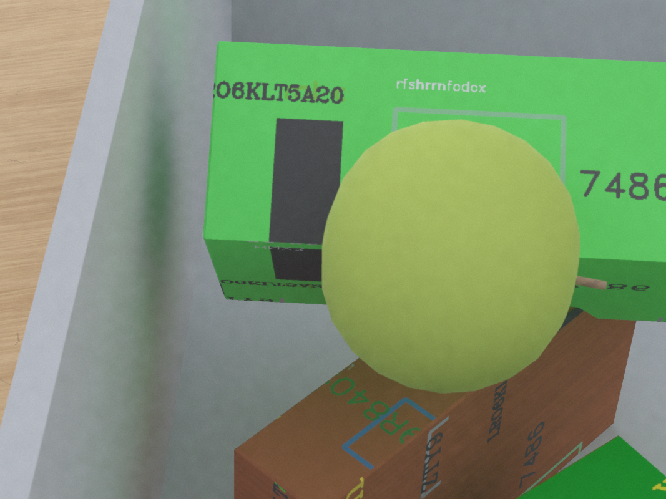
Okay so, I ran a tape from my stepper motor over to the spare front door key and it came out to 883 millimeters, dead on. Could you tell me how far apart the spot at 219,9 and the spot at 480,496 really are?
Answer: around 276 millimeters
